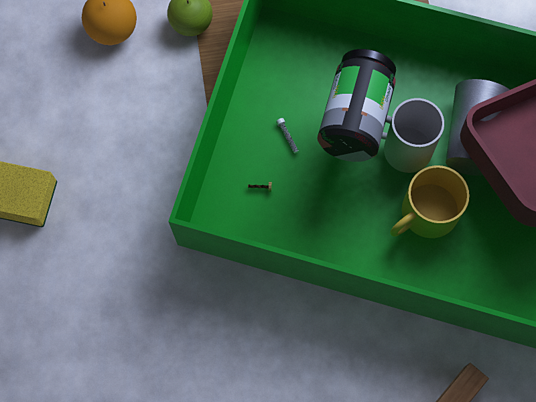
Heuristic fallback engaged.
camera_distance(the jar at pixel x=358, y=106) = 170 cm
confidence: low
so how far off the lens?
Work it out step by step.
Actual size ≈ 8.0 cm
Edge pixels: (328, 97), (387, 112)
Size in the image = sqrt((387 - 328)^2 + (112 - 97)^2) = 61 px
Focal length ≈ 970 px
Depth = focal length * actual size / size in the image = 970 * 8.0 / 61 = 127.2 cm
